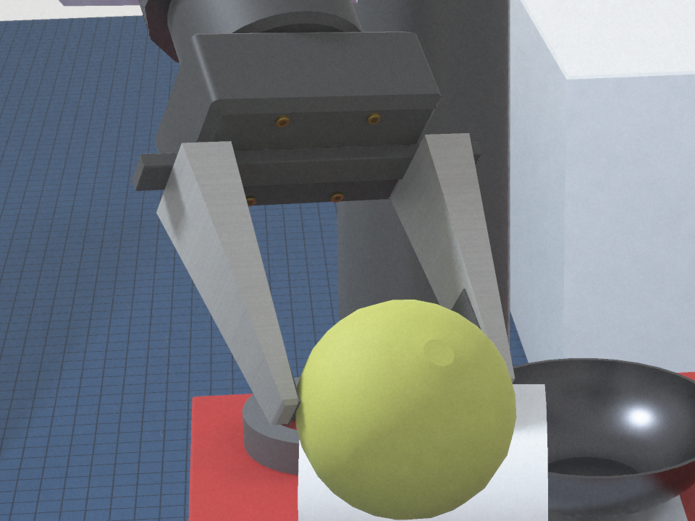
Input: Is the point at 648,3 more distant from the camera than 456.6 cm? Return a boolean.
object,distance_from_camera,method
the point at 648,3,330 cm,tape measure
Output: false
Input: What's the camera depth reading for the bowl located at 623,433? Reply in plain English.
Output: 138.6 cm from the camera.
